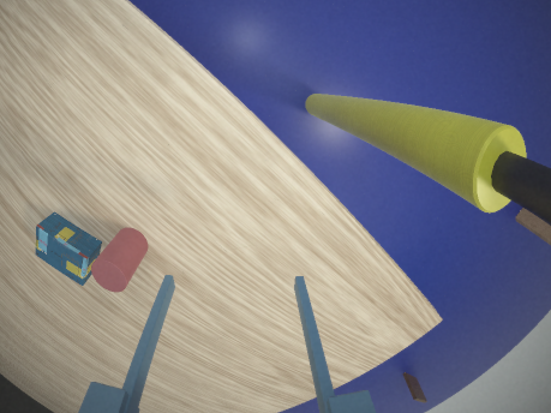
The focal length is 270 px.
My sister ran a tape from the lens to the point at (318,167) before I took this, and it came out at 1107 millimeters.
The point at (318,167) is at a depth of 1107 millimeters.
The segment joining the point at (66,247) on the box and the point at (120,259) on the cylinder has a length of 66 millimeters.
